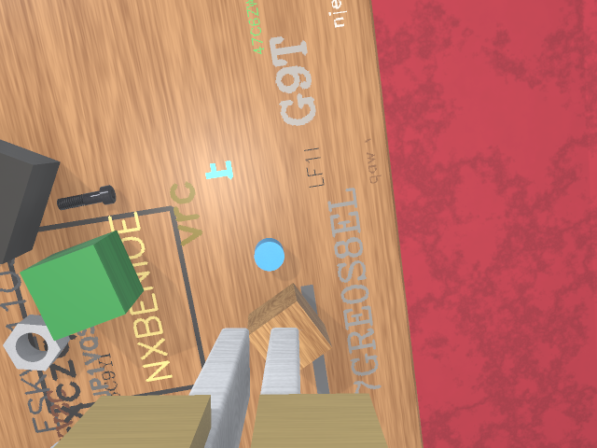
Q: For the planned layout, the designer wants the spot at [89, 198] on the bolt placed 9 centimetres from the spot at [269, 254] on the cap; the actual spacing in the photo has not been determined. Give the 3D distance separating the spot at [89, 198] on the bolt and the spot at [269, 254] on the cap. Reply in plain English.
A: Going straight from the spot at [89, 198] on the bolt to the spot at [269, 254] on the cap covers 12.3 centimetres.
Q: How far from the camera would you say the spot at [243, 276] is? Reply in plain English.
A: The scene depth at the spot at [243, 276] is 33.9 centimetres.
